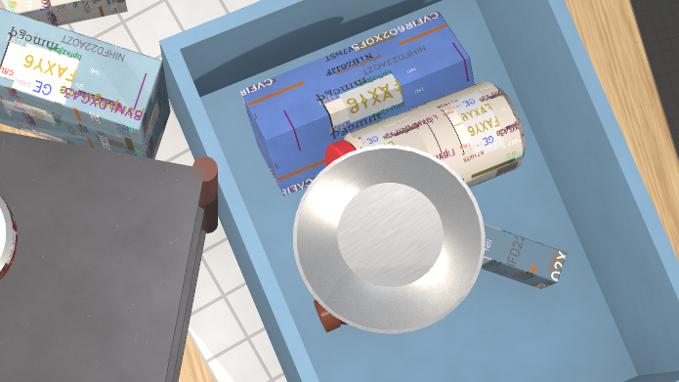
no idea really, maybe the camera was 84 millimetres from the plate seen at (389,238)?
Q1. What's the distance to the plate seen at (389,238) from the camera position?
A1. 1359 millimetres.

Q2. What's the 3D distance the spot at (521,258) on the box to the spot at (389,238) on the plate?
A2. 133 millimetres.

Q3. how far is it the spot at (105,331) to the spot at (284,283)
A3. 351 millimetres.

